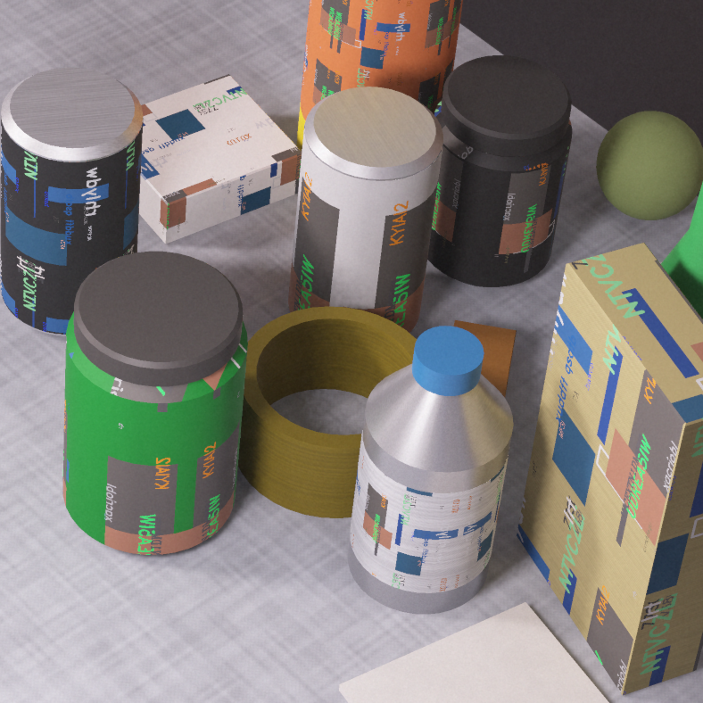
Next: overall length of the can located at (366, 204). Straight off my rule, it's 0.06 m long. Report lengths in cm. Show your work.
True span = 6.0 cm (from the question)
There's nothing to calculate: the length is 6.0 cm.
